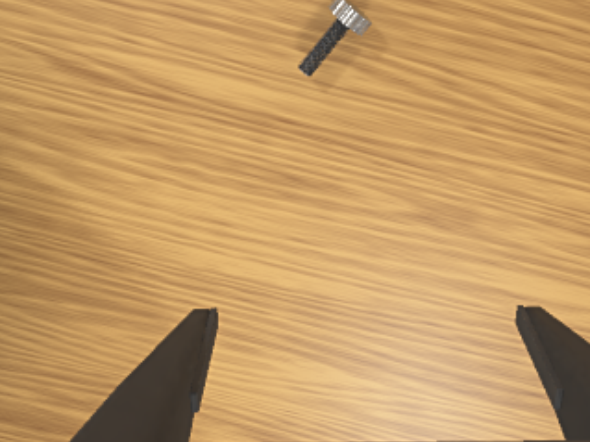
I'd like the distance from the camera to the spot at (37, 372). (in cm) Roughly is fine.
25
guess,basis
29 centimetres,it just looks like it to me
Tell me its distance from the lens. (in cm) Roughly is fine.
25
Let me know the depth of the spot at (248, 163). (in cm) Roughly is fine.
22
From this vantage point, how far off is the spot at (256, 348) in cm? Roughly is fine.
24
